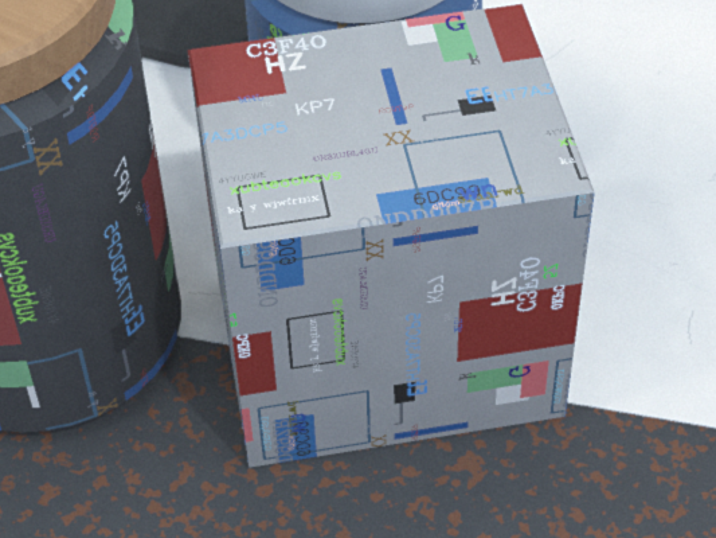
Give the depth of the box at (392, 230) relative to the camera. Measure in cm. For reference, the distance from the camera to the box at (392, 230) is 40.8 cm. 40.8
